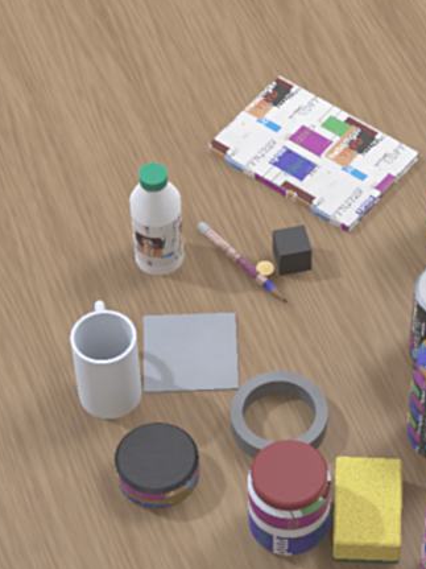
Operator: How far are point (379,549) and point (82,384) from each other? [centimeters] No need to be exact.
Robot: Close to 35 cm.
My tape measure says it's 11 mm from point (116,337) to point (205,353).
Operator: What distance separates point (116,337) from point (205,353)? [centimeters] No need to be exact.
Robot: 11 mm can't be right. It looks like about 11 cm.
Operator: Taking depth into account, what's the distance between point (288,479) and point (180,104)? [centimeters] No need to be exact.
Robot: About 60 cm.
